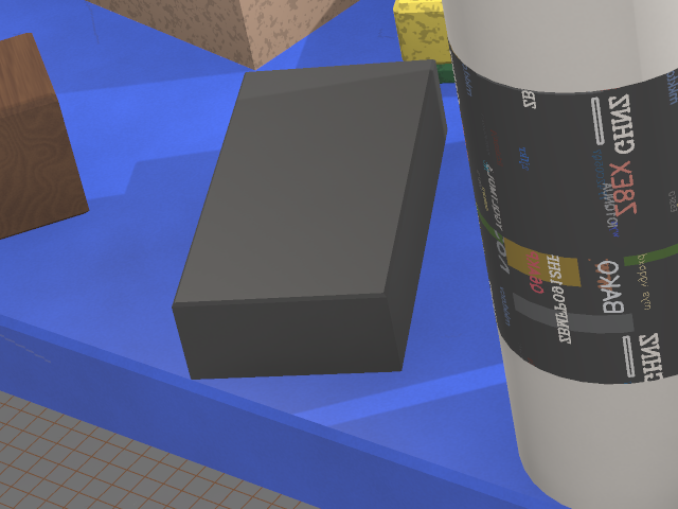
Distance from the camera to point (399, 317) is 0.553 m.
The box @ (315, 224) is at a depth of 0.565 m.
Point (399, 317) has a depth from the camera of 0.553 m.
